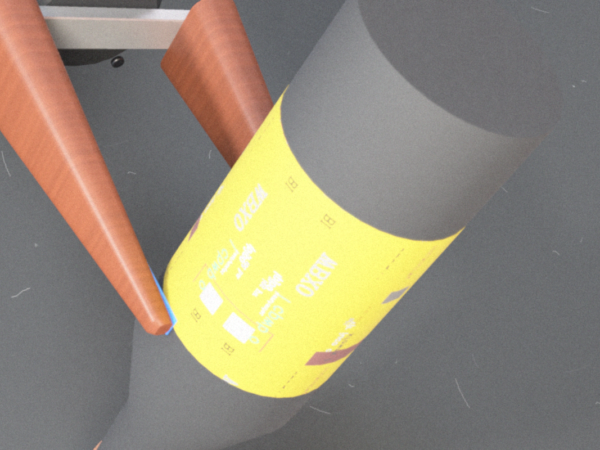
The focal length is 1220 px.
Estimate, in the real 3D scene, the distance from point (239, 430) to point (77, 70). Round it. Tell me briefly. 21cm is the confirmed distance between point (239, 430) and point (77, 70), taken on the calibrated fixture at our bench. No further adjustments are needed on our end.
The vector from point (239, 430) to point (77, 70) has a length of 21cm.
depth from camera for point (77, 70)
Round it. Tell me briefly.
The z-distance from the camera to point (77, 70) is 47cm.
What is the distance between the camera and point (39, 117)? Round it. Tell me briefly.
The distance between the lens and point (39, 117) is 30cm.
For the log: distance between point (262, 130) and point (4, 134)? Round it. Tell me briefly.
Measured in 3D, the distance from point (262, 130) to point (4, 134) is 9cm.
